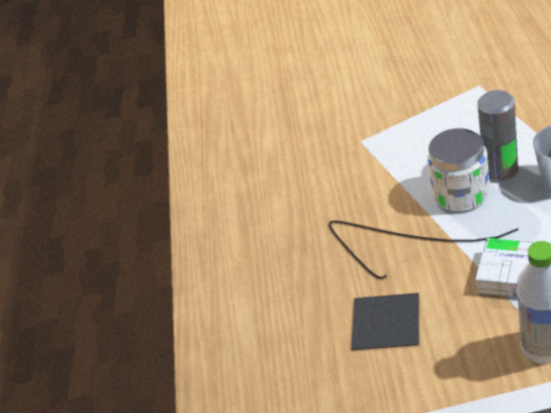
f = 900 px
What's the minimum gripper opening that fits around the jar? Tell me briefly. Somewhere near 82mm.
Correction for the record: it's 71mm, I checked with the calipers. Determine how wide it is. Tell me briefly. 71mm wide.
